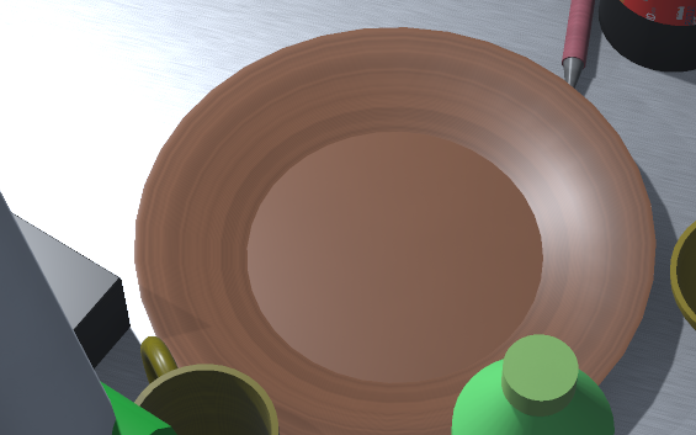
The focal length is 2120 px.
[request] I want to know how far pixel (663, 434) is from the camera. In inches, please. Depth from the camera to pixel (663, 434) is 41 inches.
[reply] 41 inches from the camera.
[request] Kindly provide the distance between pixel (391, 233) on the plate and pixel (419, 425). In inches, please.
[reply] It comes to 4.7 inches.
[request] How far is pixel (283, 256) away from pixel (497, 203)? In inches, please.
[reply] I get 4.6 inches.
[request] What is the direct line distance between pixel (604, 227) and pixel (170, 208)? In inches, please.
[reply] Straight line: 8.8 inches.
